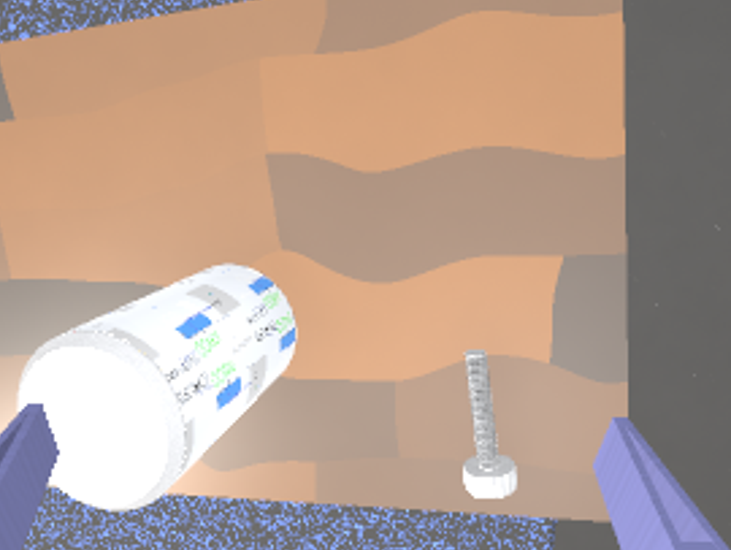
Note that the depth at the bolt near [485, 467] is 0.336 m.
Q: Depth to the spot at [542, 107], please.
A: approximately 0.31 m
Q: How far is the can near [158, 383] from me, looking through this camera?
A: approximately 0.232 m
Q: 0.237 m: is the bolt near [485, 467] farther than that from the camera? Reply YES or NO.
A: YES
